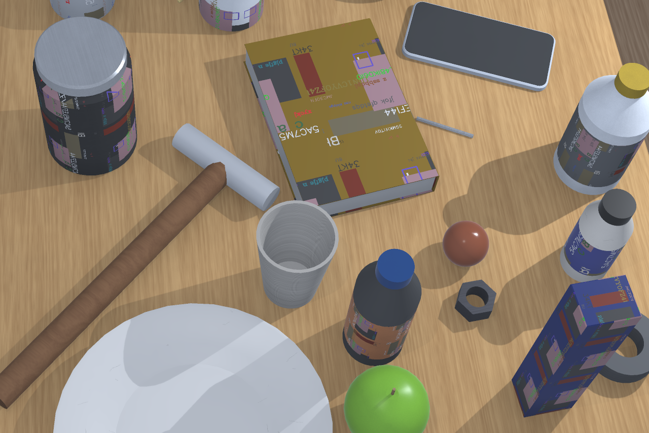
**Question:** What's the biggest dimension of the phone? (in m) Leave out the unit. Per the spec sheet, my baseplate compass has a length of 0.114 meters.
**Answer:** 0.152

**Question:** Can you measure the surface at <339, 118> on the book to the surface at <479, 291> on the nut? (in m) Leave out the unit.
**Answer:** 0.215

